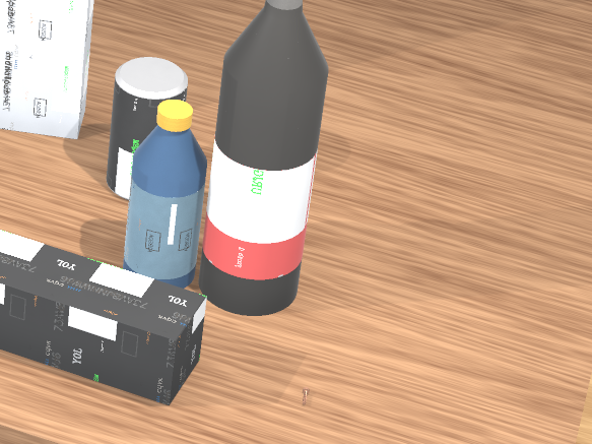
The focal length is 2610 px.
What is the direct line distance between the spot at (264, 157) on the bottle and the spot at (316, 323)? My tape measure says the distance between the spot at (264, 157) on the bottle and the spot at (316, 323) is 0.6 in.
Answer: About 0.6ft, going by the photo. Is 0.6 in a typo?
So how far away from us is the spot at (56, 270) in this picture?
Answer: 7.1ft
